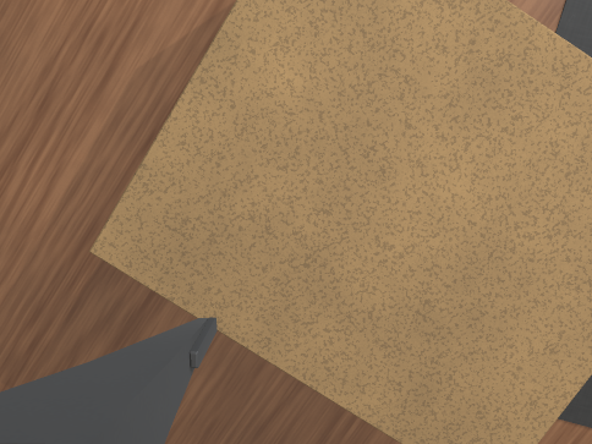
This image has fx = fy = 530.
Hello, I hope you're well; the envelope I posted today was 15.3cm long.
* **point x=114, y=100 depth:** 34.1cm
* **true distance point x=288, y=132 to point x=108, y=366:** 15.5cm
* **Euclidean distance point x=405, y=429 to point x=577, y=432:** 17.4cm
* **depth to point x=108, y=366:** 10.7cm
